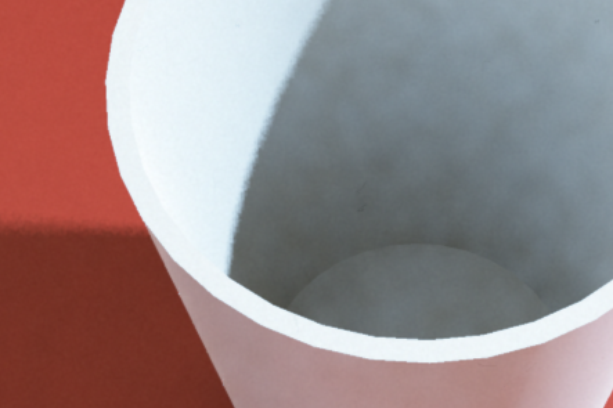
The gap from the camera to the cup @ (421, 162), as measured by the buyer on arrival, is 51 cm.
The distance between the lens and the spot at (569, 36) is 45.9 cm.
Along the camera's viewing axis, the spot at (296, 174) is 49.9 cm out.
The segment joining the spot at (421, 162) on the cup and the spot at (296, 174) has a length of 2.9 cm.
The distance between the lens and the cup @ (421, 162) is 51 cm.
